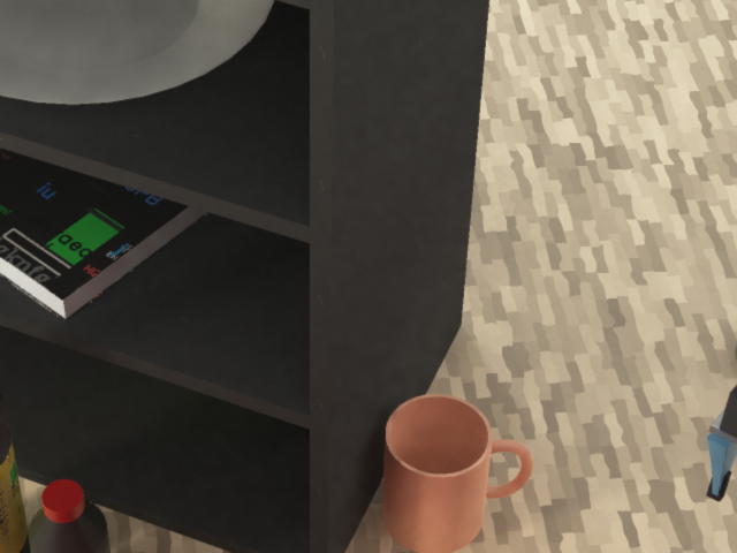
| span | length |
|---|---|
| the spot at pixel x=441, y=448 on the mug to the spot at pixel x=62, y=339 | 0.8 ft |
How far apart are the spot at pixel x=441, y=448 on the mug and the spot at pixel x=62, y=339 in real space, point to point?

0.8 ft

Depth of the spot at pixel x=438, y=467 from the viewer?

around 3.7 ft

